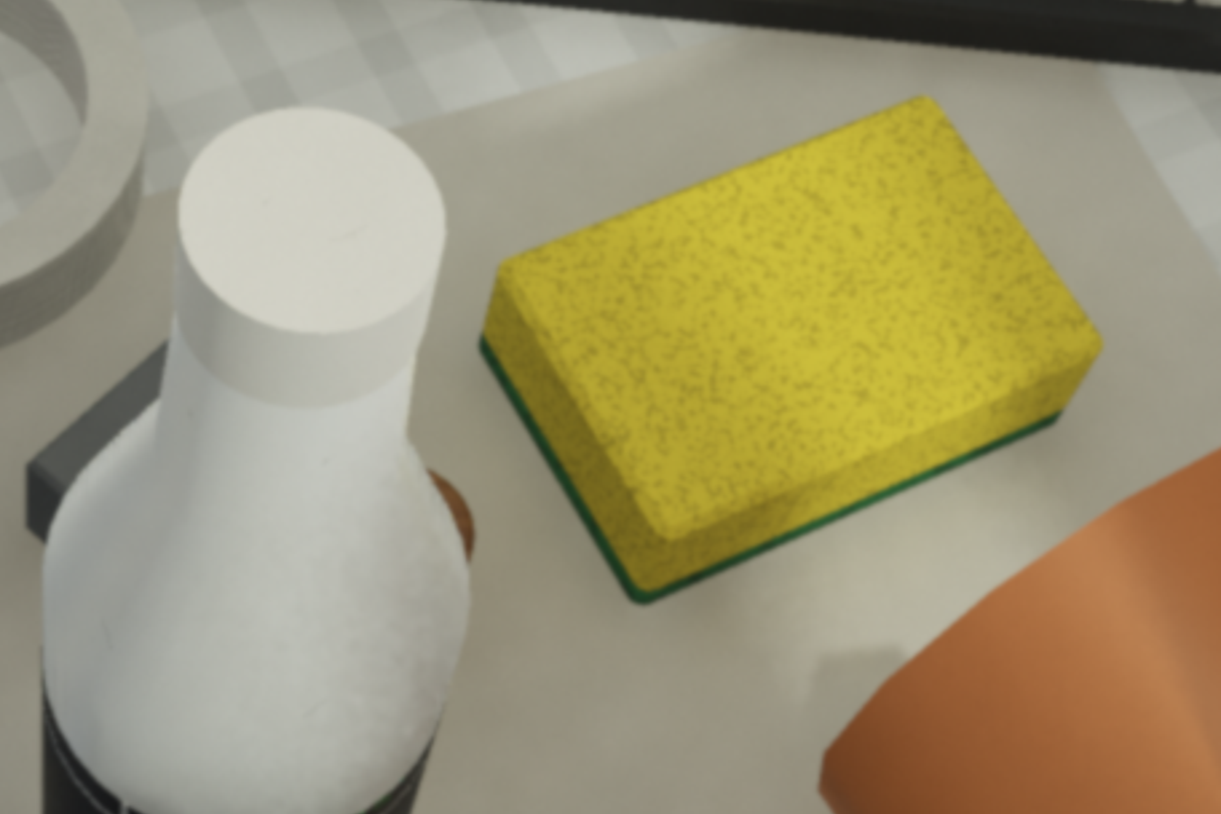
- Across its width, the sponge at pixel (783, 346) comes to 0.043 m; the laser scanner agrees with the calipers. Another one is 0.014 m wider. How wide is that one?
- 0.057 m
